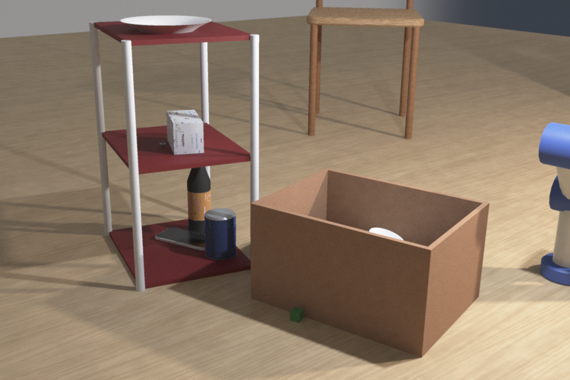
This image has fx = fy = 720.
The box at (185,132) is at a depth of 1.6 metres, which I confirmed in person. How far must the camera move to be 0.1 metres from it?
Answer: That comes to 1.5 metres.
